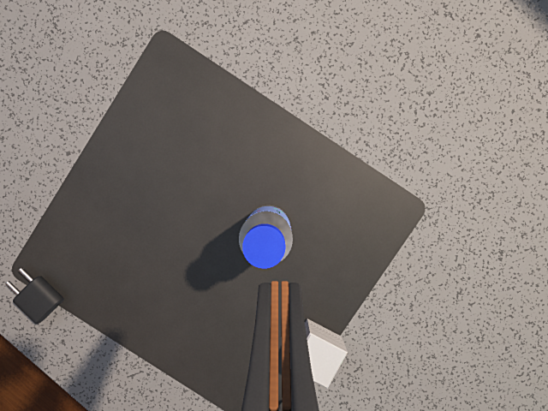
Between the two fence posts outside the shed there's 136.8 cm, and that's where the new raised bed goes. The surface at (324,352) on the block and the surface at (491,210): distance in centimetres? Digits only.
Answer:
21.4
